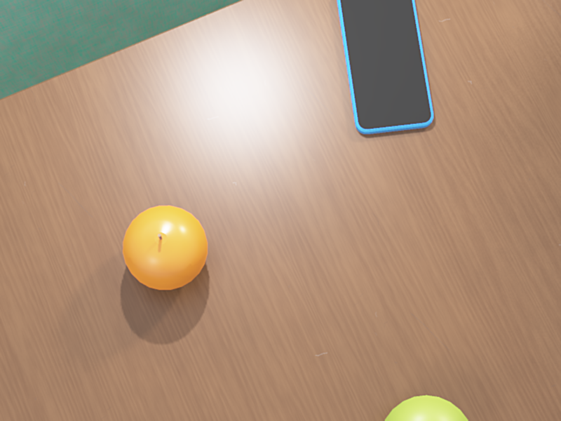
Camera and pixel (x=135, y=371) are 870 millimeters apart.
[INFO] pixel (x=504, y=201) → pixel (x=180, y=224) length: 284 millimeters
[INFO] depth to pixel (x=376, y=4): 949 millimeters
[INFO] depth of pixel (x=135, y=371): 870 millimeters
